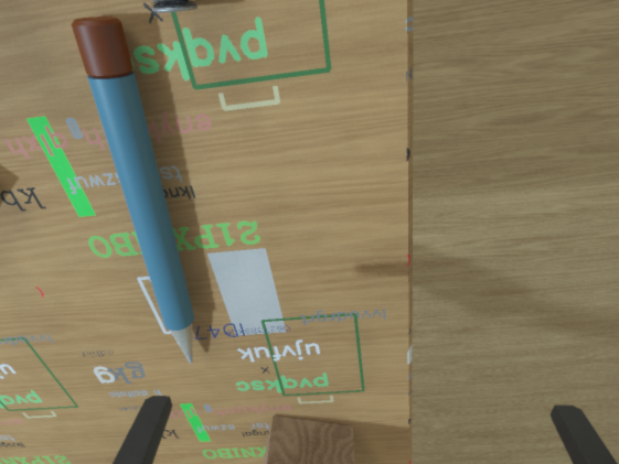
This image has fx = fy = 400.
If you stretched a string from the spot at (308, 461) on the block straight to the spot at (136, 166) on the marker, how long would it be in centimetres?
approx. 16.6 cm
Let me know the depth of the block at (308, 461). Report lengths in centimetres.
approx. 20.4 cm
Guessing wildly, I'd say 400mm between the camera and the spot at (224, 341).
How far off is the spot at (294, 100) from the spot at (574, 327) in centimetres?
approx. 133.6 cm
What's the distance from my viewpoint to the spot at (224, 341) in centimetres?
approx. 19.1 cm
